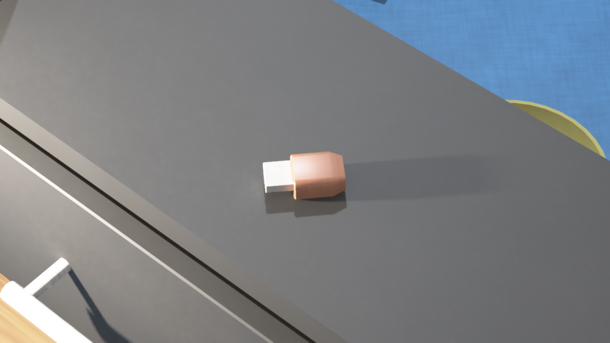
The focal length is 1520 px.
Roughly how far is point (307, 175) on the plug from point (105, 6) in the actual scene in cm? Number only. 16.2
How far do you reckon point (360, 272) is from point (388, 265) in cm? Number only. 1.3
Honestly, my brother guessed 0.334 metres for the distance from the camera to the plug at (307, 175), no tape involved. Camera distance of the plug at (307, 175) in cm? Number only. 68.4
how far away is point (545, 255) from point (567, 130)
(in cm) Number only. 45.6
